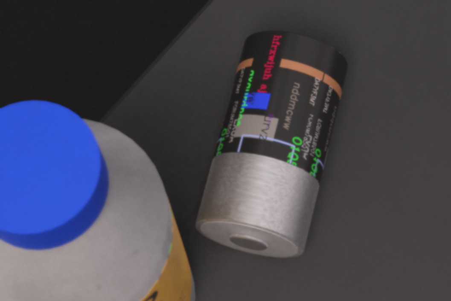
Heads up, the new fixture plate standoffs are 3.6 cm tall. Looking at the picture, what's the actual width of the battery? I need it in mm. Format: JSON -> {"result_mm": 32}
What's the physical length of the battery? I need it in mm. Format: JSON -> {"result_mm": 67}
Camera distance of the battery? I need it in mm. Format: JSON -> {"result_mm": 377}
